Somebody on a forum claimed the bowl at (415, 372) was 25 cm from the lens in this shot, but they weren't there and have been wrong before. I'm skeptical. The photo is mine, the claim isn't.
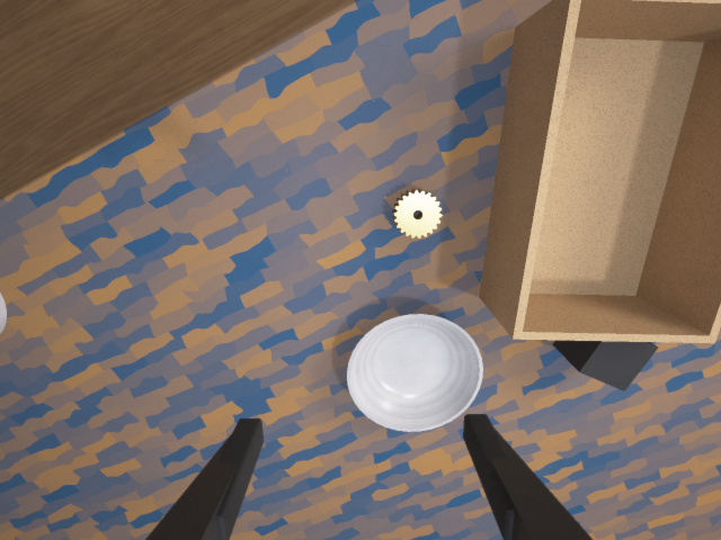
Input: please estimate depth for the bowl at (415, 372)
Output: 37.4 cm.
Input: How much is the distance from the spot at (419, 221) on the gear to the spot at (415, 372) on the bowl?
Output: 15.3 cm.
